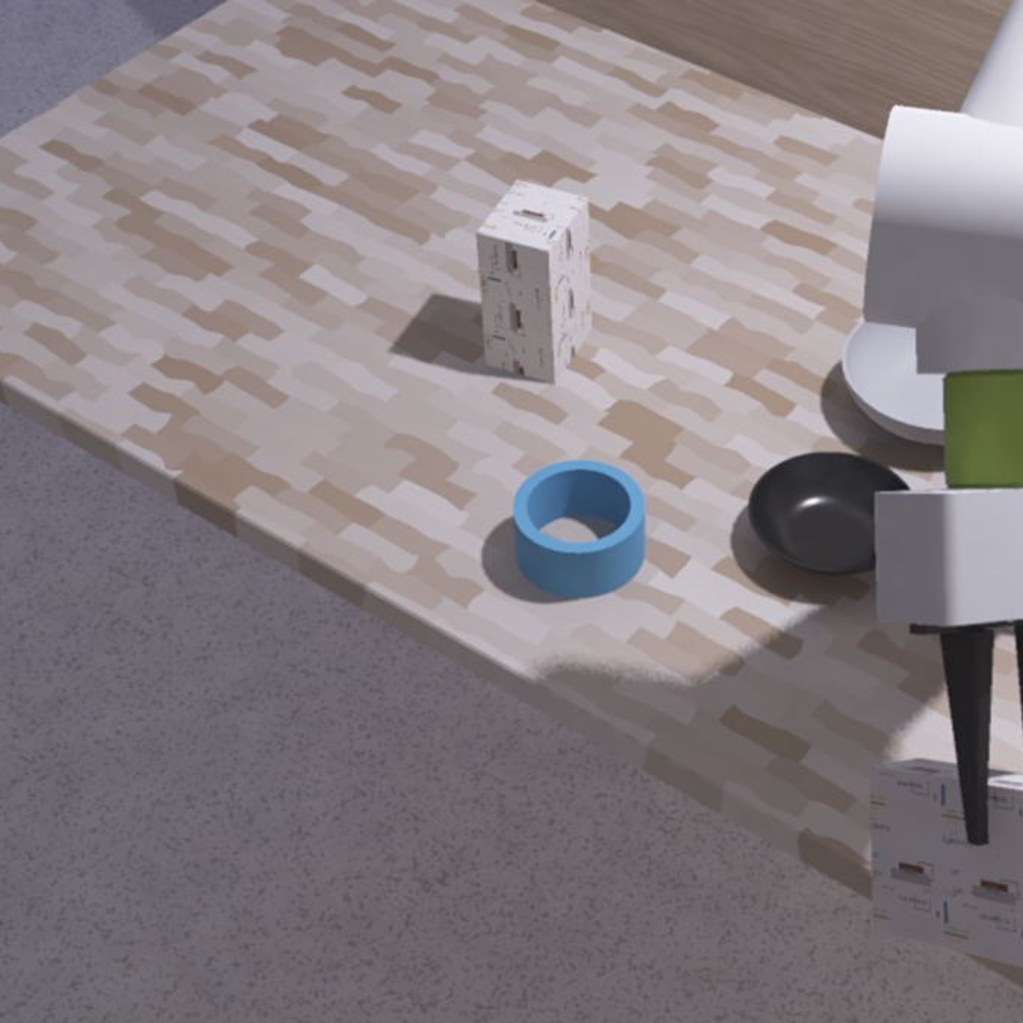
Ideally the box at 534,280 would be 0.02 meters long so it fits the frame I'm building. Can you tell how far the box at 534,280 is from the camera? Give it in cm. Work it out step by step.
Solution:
Real span ≈ 15.4 cm
Endpoints: (530, 183), (536, 377)
Span in the image = √((536 − 530)² + (377 − 183)²) = 194 px
Focal length ≈ 2060 px
Depth = focal length × real span / span in the image = 2060 × 15.4 / 194 = 163.5 cm
